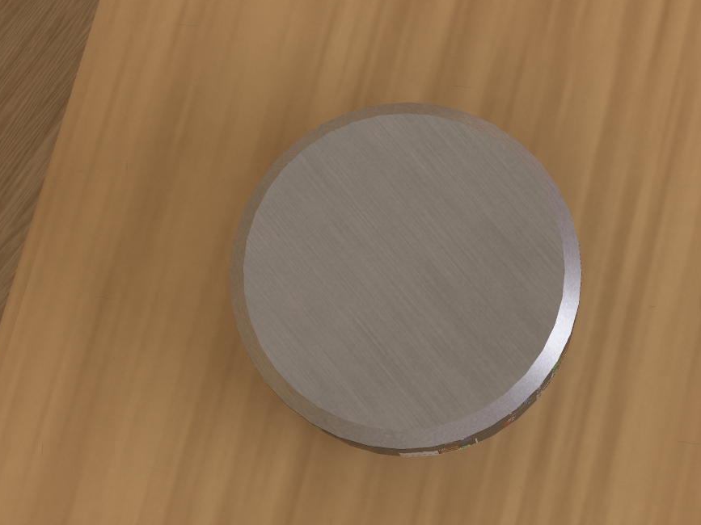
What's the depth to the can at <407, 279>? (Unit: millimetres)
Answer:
Approximately 381 millimetres
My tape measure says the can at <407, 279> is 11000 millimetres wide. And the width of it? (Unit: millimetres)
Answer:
About 85 millimetres, going by the photo. Is 11000 millimetres a typo?
